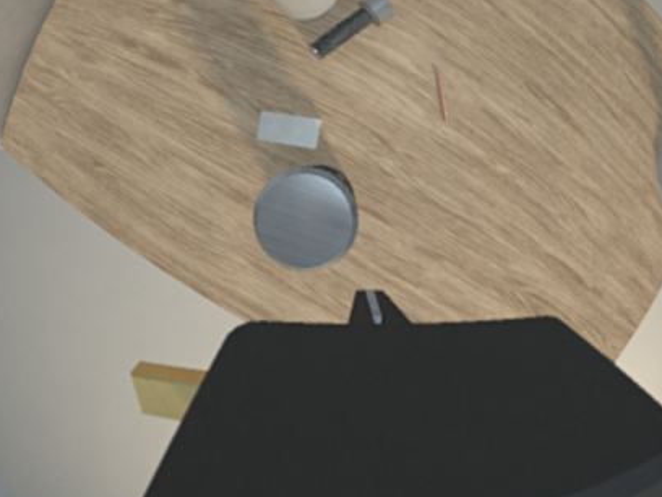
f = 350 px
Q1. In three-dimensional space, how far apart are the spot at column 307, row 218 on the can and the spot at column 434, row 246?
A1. 17.1 cm.

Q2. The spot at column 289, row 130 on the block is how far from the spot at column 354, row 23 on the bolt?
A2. 11.5 cm.

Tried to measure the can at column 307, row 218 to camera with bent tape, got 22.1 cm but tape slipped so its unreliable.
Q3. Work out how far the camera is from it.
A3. 20.9 cm.

